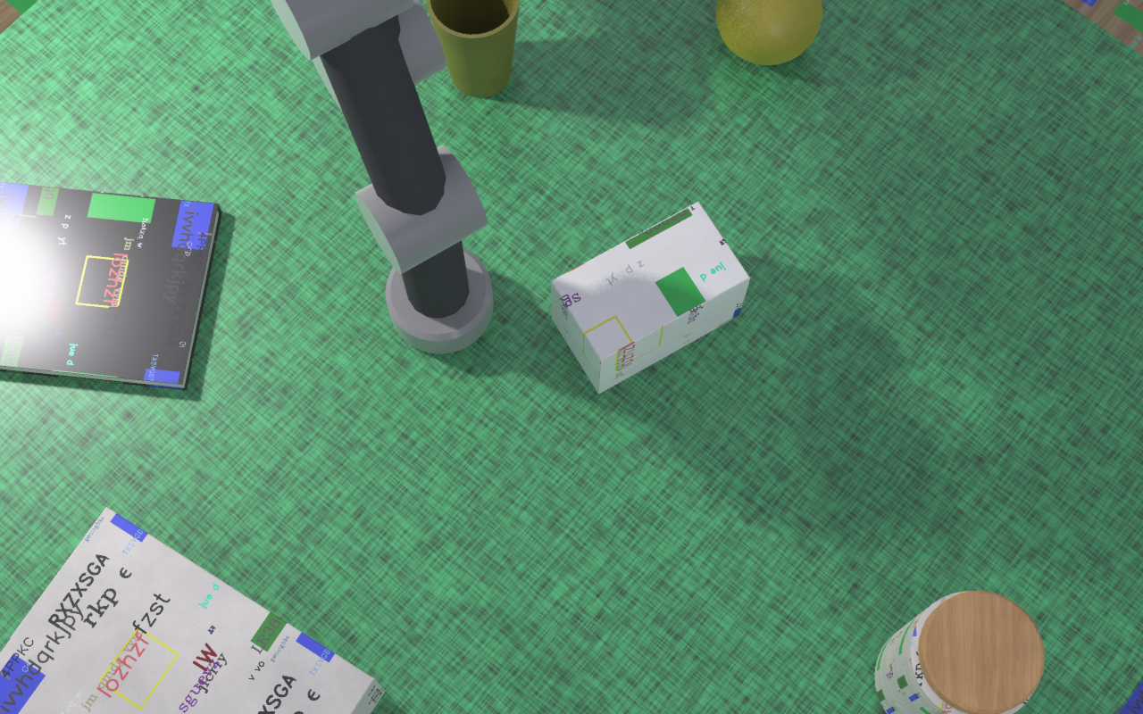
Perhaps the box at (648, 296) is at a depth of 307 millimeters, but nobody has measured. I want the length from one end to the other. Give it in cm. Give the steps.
Depth: about 108.1 cm
Endpoints: (566, 342), (731, 250)
Span in pixels = sqrt((731 - 566)^2 + (342 - 250)^2) = 189 px
Focal length: about 1530 px
True span = depth * span in pixels / focal length = 108.1 * 189 / 1530 = 13.4 cm
